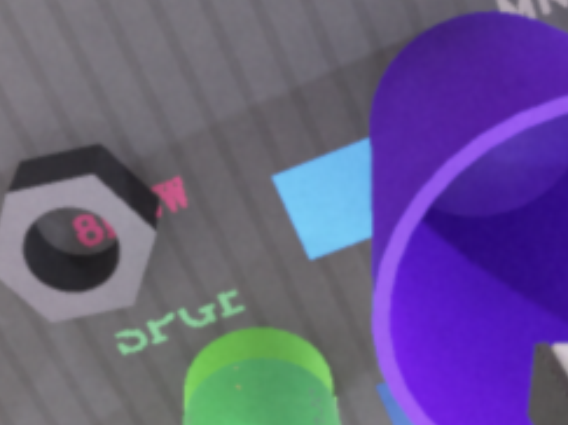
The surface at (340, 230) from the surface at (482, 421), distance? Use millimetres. 84 millimetres
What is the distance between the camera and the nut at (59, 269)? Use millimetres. 278 millimetres
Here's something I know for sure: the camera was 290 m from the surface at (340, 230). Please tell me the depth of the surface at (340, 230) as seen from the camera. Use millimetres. Roughly 290 millimetres. The 290 m figure must have the wrong number or unit.
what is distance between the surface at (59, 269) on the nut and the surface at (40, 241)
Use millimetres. 10 millimetres
